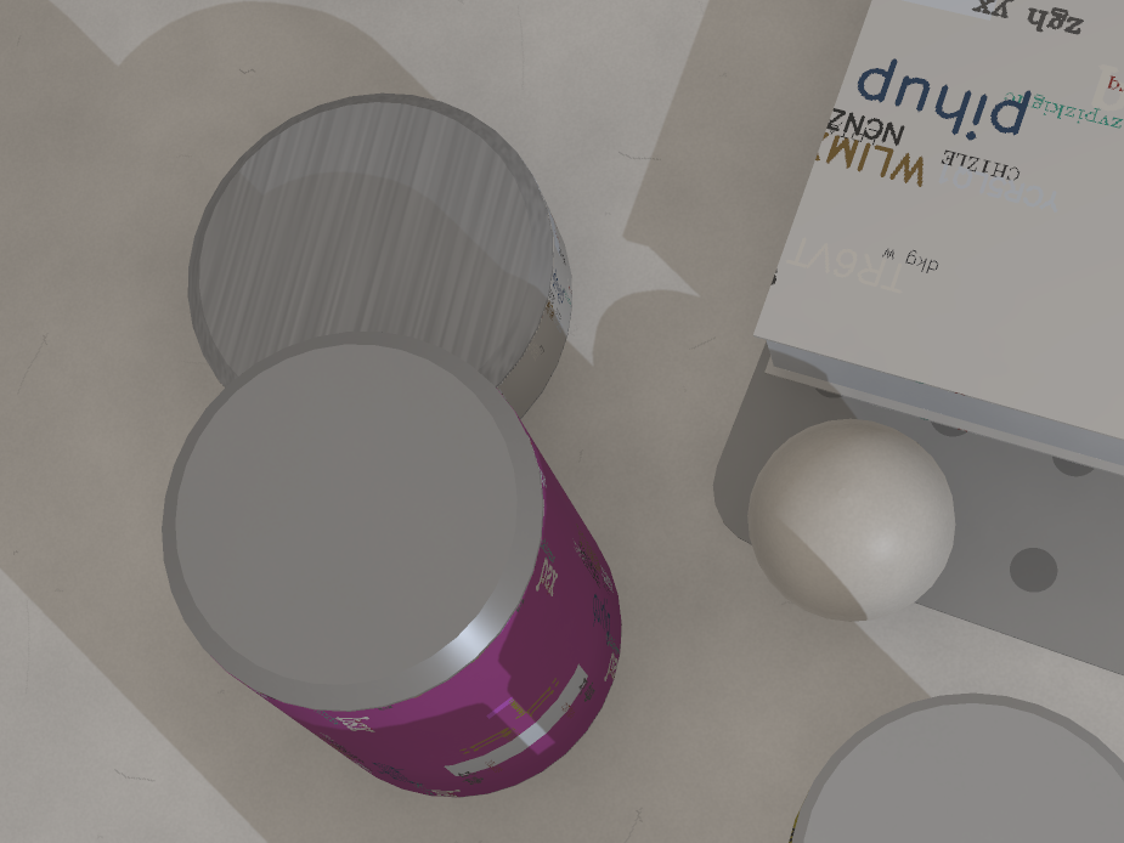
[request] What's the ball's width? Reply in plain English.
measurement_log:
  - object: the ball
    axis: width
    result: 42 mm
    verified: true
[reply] 42 mm
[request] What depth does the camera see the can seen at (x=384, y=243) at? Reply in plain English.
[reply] 588 mm from the camera.
